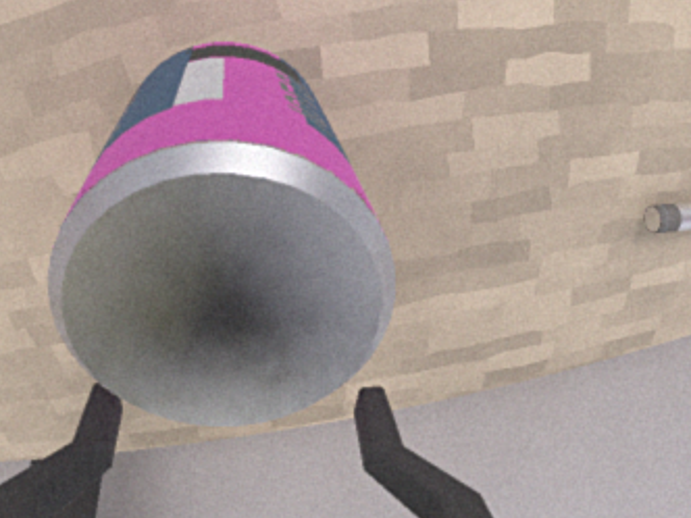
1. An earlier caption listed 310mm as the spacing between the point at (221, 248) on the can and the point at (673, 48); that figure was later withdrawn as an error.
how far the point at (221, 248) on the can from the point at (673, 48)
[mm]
229mm
